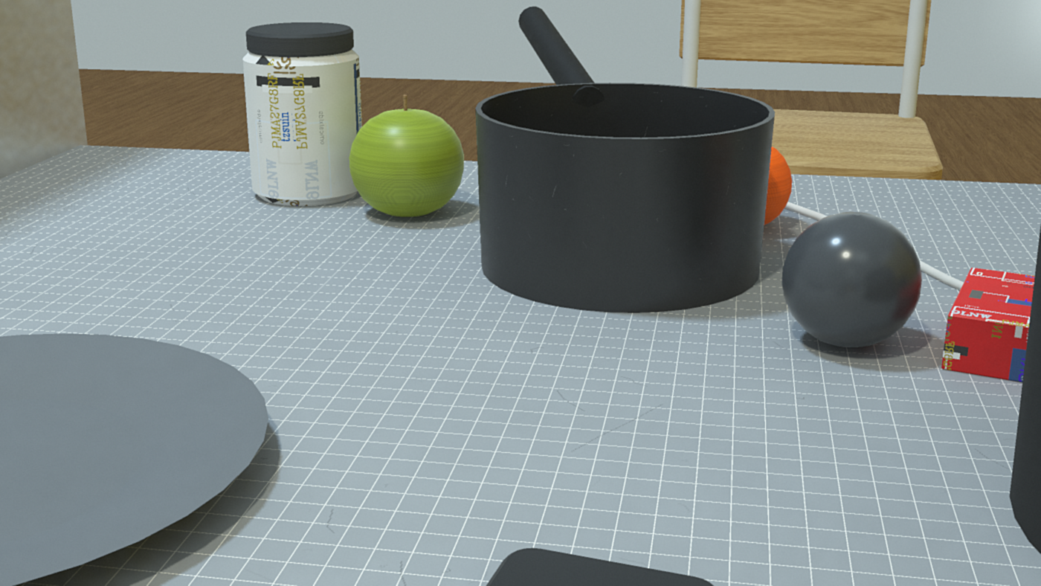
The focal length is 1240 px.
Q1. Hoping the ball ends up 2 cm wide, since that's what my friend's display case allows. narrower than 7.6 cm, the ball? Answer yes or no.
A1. yes

